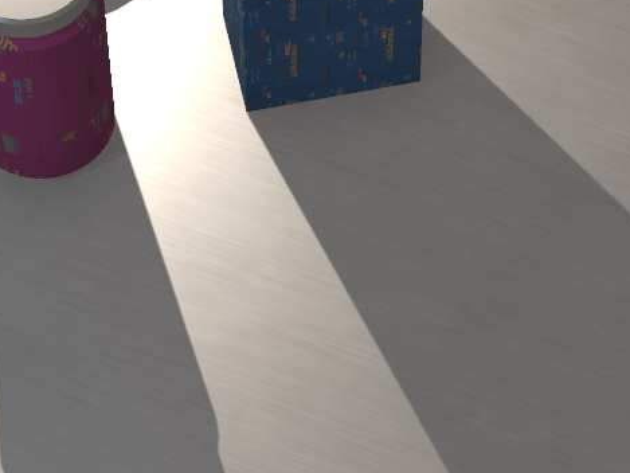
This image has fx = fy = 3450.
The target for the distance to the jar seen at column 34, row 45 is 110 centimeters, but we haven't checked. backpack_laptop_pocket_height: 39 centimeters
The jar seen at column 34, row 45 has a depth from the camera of 171 centimeters.
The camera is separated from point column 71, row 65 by 174 centimeters.
